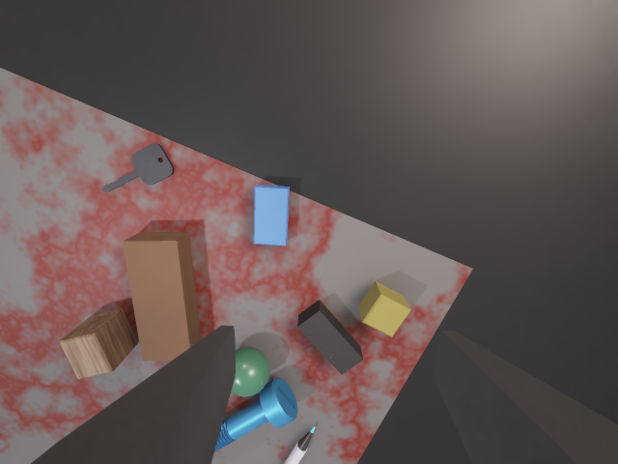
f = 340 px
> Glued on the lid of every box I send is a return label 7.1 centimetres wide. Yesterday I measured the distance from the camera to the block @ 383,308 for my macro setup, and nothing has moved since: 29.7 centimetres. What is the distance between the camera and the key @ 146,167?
around 29.6 centimetres
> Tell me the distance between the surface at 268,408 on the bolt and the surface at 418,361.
around 15.8 centimetres
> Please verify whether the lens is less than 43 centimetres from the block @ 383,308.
yes
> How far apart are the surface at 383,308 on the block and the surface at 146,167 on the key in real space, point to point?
around 24.3 centimetres
